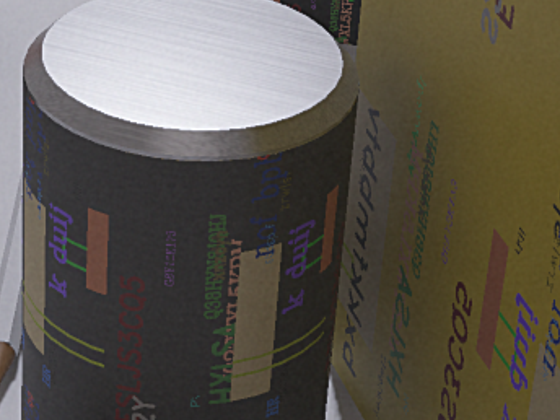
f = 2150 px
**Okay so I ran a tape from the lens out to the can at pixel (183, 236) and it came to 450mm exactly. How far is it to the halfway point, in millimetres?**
225

